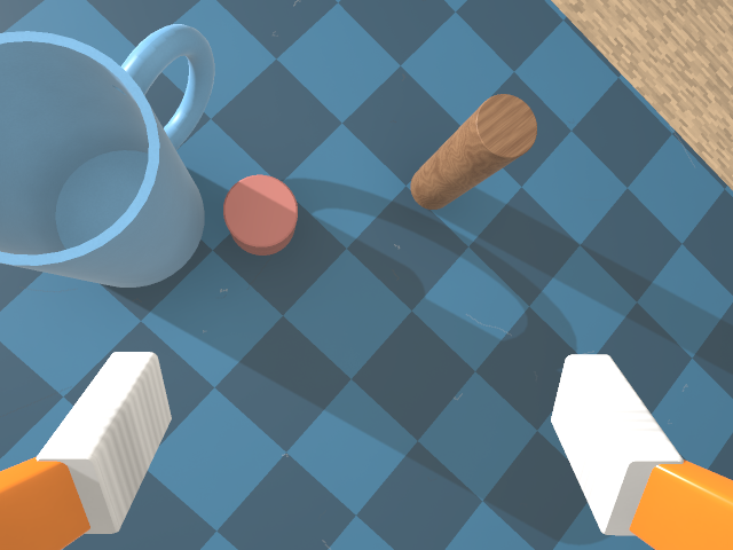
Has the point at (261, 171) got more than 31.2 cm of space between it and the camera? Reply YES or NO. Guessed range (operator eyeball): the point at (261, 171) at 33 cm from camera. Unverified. NO
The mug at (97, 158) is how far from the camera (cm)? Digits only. 23.3
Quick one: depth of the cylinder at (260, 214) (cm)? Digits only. 21.8
